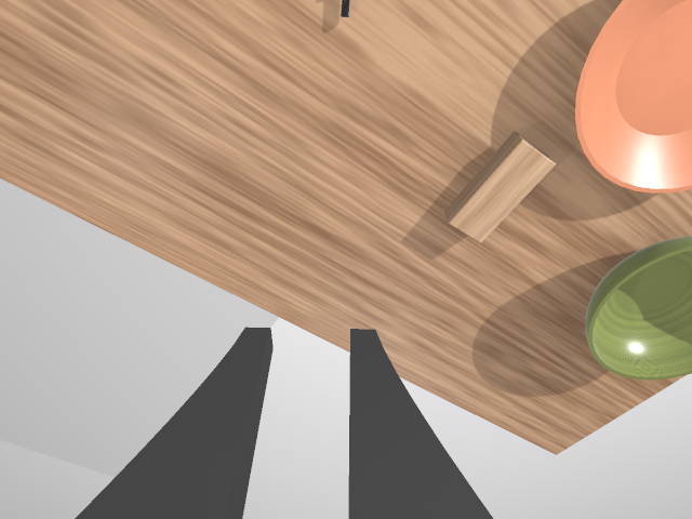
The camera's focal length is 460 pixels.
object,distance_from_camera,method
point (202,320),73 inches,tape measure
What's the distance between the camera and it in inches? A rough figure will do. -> 73 inches
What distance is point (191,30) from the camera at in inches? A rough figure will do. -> 13 inches
